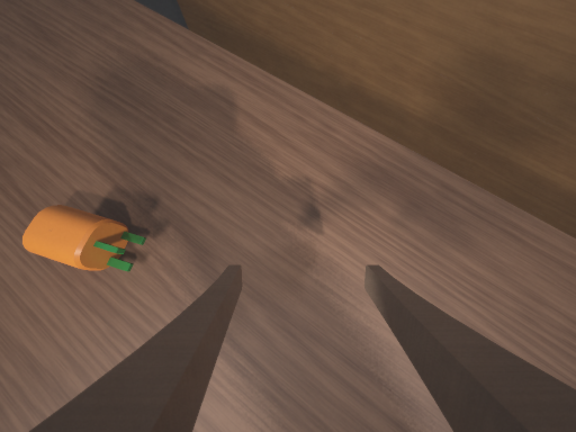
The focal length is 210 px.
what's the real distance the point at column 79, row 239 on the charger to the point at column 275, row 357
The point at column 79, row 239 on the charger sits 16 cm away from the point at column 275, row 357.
16 cm
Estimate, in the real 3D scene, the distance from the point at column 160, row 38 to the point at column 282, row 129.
Straight line: 20.2 cm.
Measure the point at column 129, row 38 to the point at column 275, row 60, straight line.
40.9 cm
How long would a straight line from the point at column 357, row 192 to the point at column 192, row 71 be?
I get 22.8 cm.
